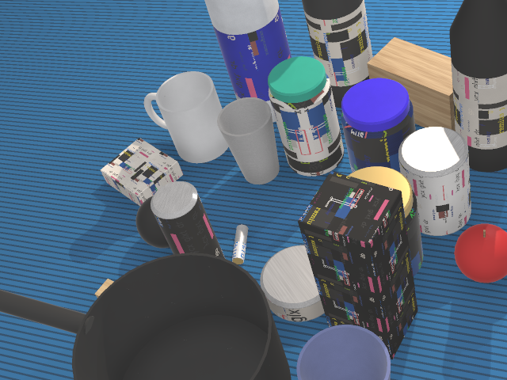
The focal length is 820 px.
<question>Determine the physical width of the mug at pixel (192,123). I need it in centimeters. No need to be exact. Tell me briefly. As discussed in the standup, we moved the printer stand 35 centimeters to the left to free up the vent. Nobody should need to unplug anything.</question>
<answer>The mug at pixel (192,123) has a width of 8 centimeters.</answer>
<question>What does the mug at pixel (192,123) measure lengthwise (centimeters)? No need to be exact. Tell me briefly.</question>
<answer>The overall length of the mug at pixel (192,123) works out to 12 centimeters.</answer>
